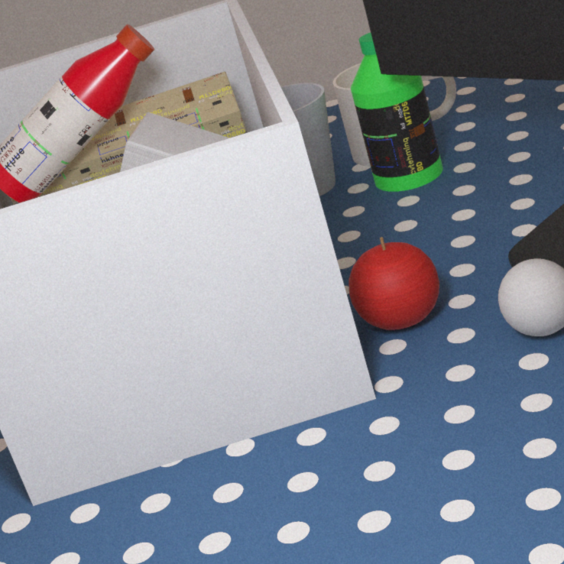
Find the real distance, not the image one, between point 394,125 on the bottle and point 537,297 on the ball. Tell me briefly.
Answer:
~350 millimetres
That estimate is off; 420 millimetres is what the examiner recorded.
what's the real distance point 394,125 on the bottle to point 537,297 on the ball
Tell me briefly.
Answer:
Based on your figure, 420 millimetres.
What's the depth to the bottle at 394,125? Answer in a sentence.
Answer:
The camera is 1501 millimetres from the bottle at 394,125.
